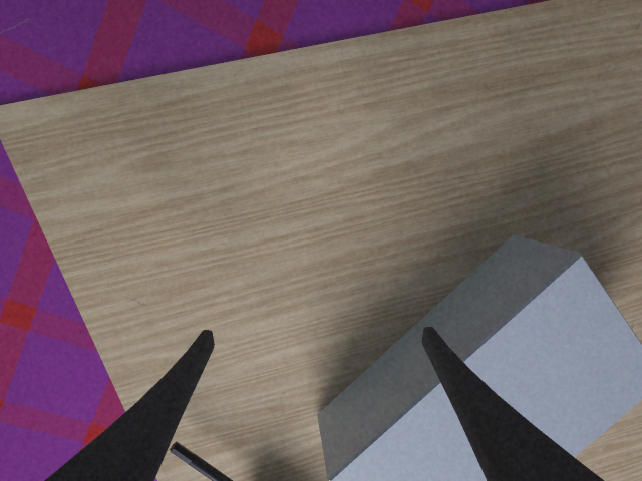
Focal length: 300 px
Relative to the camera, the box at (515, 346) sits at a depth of 4.3 in.
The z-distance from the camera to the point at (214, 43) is 4.1 in.
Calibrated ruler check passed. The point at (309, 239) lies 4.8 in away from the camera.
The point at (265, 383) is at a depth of 5.2 in.
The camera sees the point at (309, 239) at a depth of 4.8 in.
